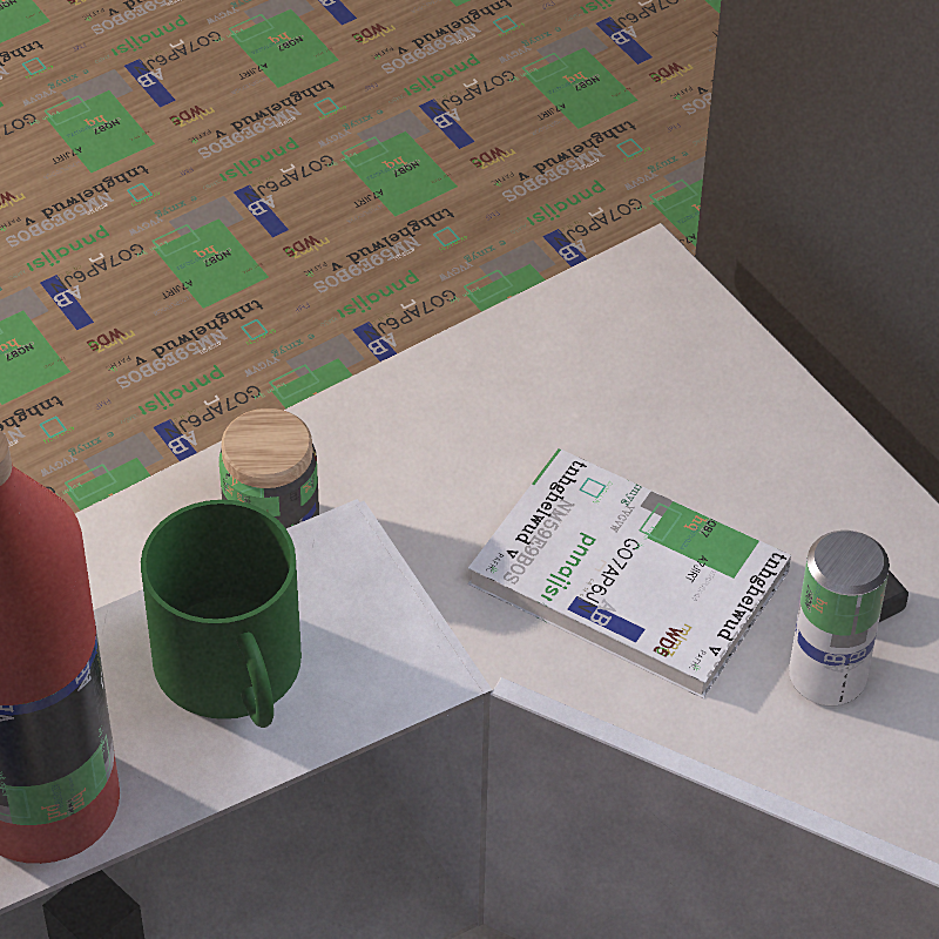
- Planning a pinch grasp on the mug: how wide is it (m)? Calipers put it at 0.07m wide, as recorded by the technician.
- 0.07m.
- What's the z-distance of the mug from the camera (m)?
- 1.43m.
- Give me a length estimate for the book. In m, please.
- 0.16m.
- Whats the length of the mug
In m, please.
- 0.1m.
